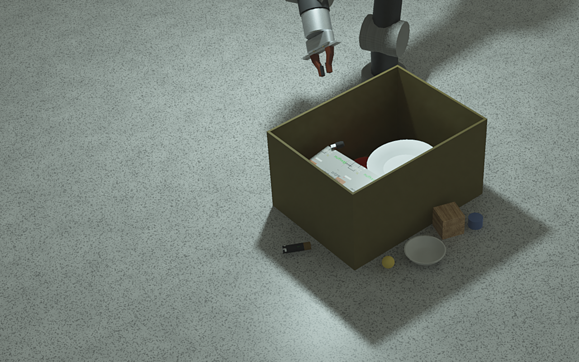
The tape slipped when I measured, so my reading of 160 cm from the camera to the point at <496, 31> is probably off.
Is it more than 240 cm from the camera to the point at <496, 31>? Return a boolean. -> true
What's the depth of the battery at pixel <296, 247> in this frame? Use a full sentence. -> The distance between the lens and the battery at pixel <296, 247> is 260 cm.
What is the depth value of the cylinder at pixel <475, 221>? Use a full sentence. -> The cylinder at pixel <475, 221> is at a depth of 262 cm.
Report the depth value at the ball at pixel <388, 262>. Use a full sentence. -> The depth of the ball at pixel <388, 262> is 253 cm.
